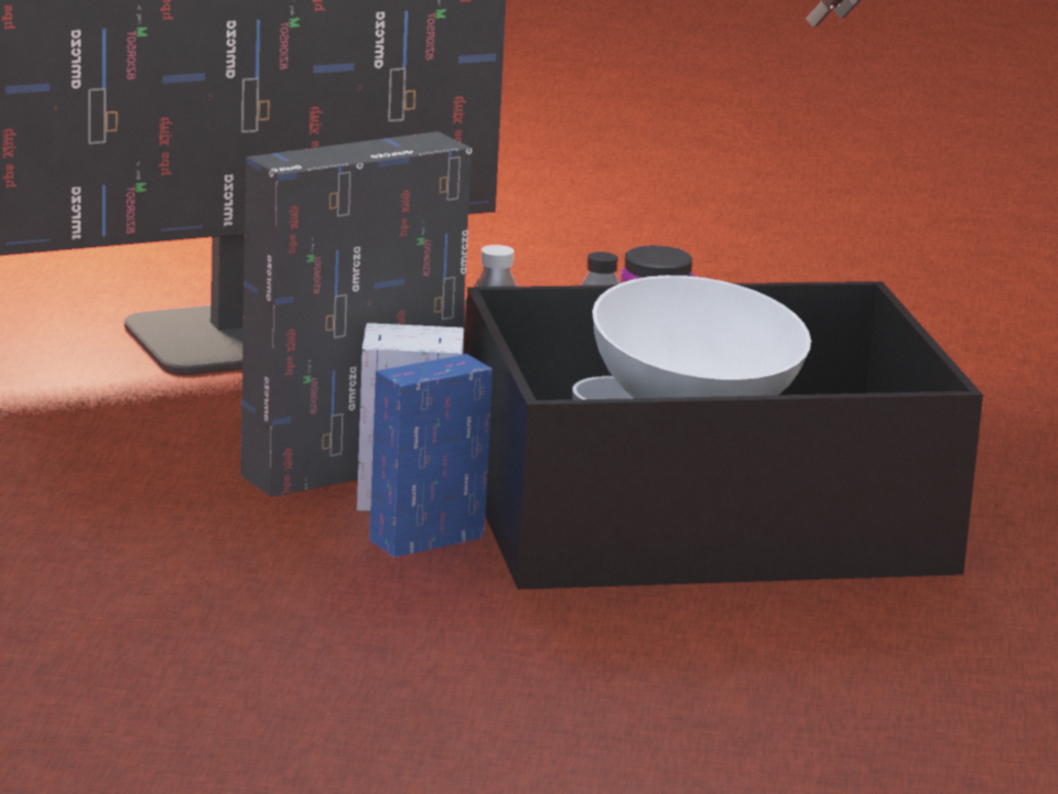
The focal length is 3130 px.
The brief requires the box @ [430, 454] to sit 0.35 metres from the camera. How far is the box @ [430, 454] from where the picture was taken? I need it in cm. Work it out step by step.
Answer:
Real span ~ 16.8 cm
Endpoints: (427, 549), (434, 360)
Span in the image = sqrt((434 - 427)**2 + (549 - 360)**2) = 189 px
Depth = focal length * real span / span in the image = 3130 * 16.8 / 189 = 278.2 cm
